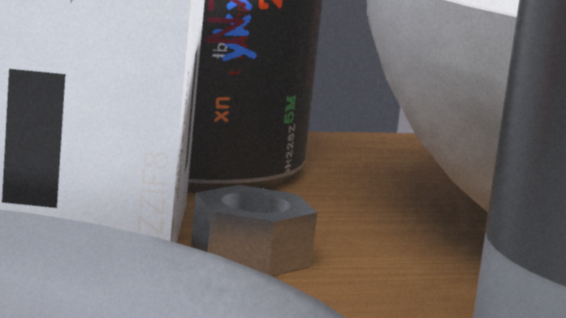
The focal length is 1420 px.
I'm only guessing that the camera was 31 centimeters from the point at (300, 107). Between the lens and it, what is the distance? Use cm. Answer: 39.8 cm
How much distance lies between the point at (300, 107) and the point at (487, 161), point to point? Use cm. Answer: 9.1 cm
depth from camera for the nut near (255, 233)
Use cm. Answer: 32.3 cm
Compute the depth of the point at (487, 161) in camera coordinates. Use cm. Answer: 31.8 cm
